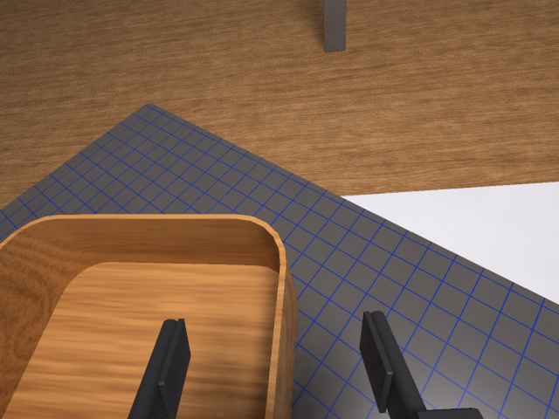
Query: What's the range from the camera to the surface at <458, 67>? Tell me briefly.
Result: Close to 1382 mm.
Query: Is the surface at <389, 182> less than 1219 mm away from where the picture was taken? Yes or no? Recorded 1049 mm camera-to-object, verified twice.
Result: Yes.
